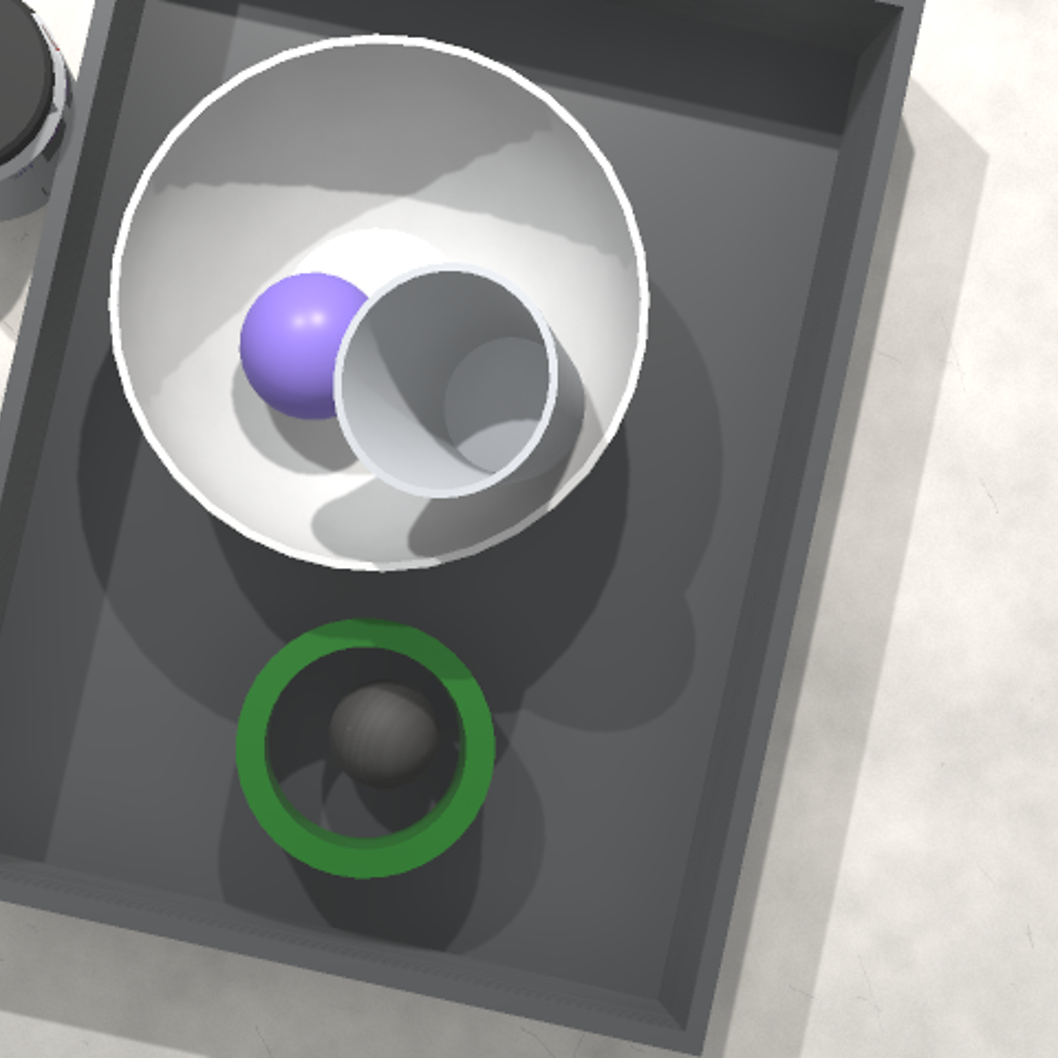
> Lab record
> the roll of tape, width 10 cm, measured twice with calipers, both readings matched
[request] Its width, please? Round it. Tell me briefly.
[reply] No need to estimate: it's 10 cm.
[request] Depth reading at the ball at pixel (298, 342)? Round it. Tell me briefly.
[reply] That's 87 cm.
